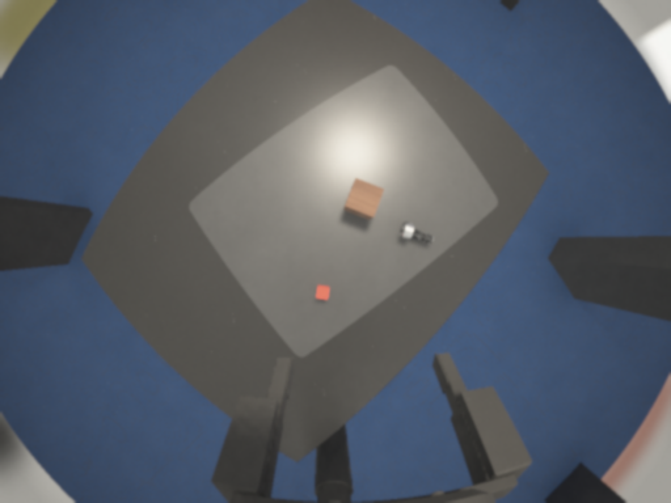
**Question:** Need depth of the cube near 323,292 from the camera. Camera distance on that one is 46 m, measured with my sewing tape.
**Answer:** That 46 m doesn't fit this picture. I'd estimate 46.1 centimetres.

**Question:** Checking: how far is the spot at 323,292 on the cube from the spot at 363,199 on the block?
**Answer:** I'd say 16.4 centimetres.

